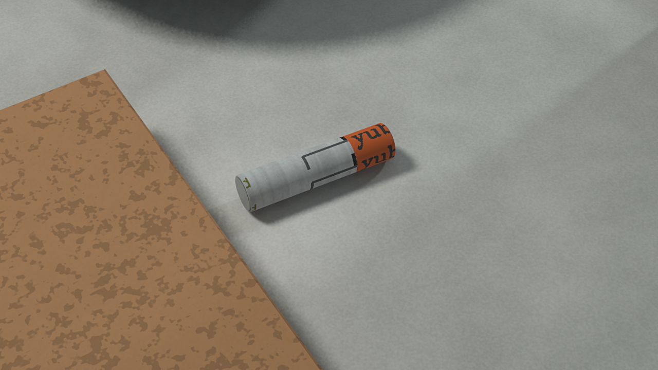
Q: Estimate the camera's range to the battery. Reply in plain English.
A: The battery sits about 25.9 cm away.
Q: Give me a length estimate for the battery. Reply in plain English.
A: It's about 4.5 cm long.
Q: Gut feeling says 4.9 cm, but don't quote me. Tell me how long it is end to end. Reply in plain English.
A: It's 4.5 cm long.
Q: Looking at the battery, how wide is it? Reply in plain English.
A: 1 cm wide.
